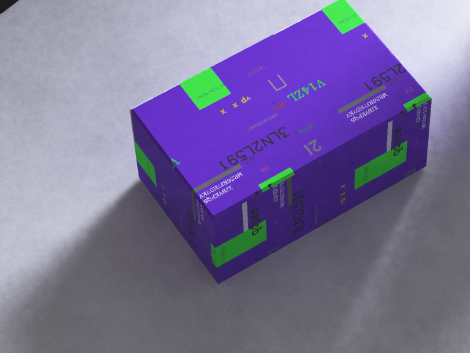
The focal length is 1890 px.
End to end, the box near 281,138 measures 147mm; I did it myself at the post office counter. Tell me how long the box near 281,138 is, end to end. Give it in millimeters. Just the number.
147
